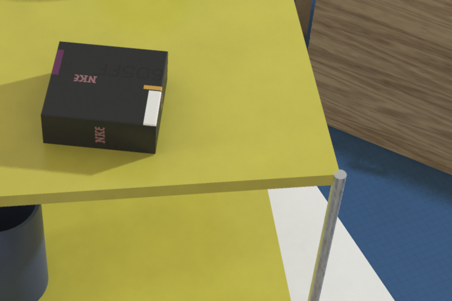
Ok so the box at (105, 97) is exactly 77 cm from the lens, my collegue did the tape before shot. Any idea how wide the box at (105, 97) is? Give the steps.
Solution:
Depth = 77.0 cm, as given
Edges: (46, 91), (163, 102)
Size in the image = sqrt((163 - 46)^2 + (102 - 91)^2) = 118 px
Focal length ≈ 1140 px
True size = depth * size in the image / focal length = 77.0 * 118 / 1140 = 8.0 cm
